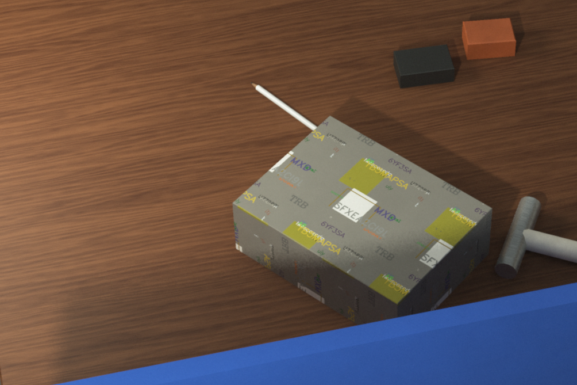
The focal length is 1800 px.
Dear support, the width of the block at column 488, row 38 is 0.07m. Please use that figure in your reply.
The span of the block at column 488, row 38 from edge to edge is 0.07m.
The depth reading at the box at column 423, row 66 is 2.4m.
